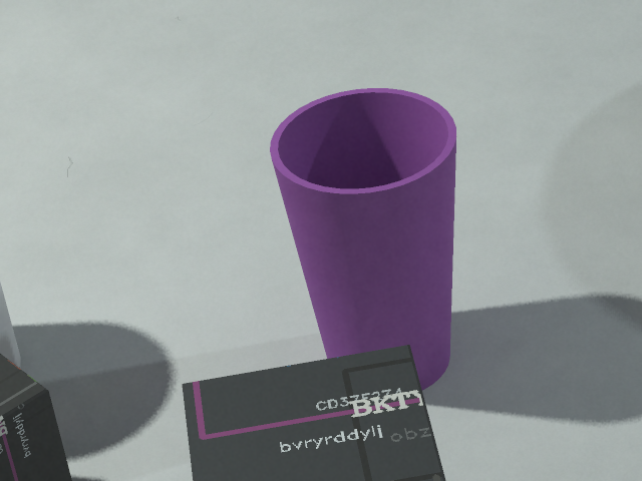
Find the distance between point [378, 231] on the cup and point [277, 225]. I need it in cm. ~16.2 cm.
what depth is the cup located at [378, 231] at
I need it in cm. ~70.1 cm.
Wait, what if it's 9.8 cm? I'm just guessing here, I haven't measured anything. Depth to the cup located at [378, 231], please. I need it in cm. ~70.1 cm.
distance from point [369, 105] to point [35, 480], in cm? ~18.7 cm.
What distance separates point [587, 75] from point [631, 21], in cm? ~5.2 cm.
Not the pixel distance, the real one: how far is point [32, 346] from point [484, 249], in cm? ~19.1 cm.
